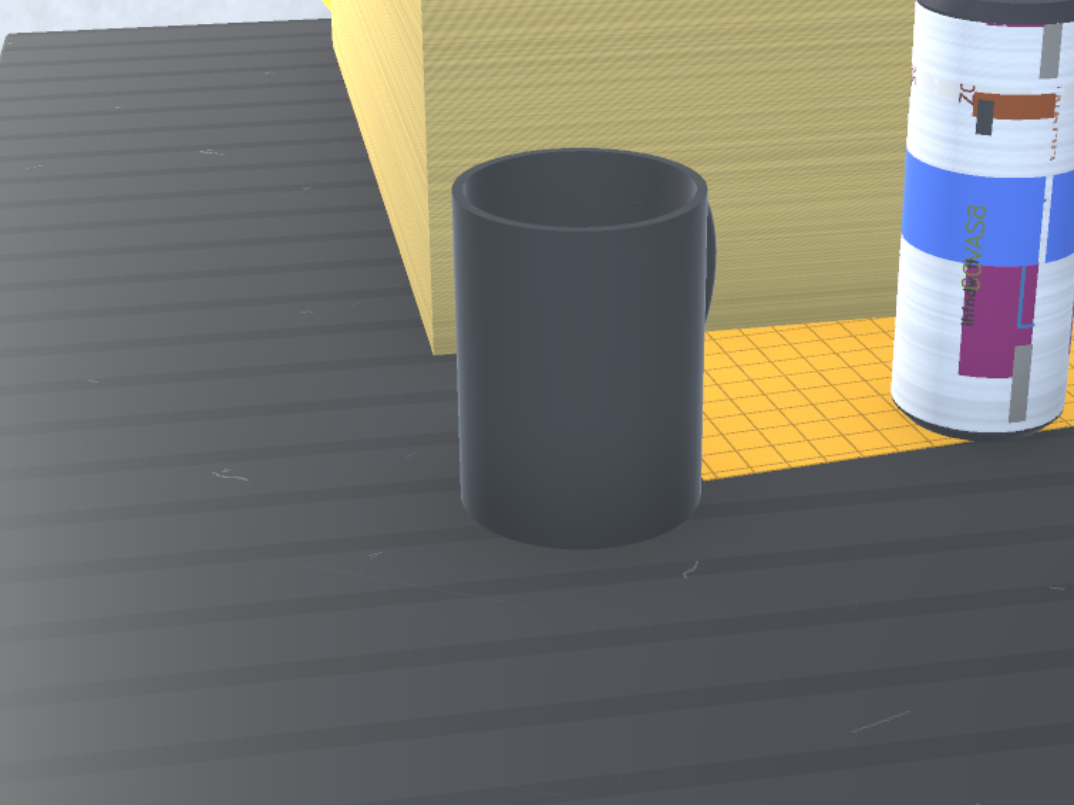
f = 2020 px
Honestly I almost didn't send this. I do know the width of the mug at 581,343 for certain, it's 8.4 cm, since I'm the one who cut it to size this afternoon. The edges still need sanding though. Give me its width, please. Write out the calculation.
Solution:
True size = 8.4 cm (your figure)
So the width is 8.4 cm.
